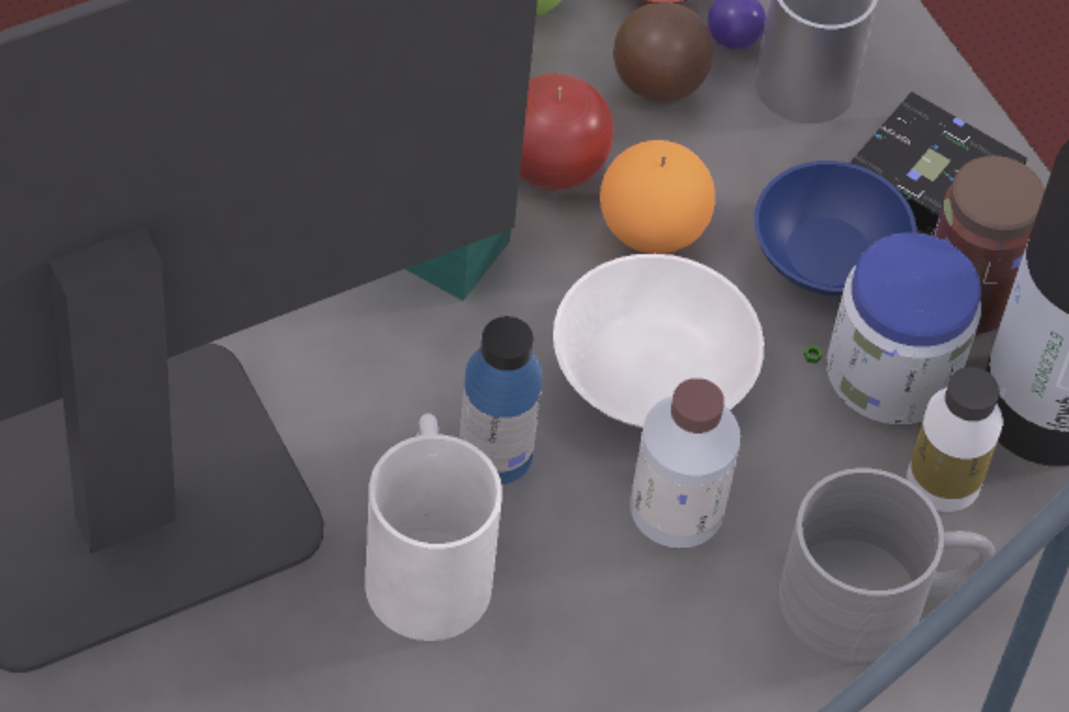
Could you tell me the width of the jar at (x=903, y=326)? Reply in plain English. For the jar at (x=903, y=326), the width is 0.08 m.
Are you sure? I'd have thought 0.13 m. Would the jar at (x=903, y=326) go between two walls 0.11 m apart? yes
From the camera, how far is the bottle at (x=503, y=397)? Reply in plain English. Along the camera's viewing axis, the bottle at (x=503, y=397) is 1.83 m out.
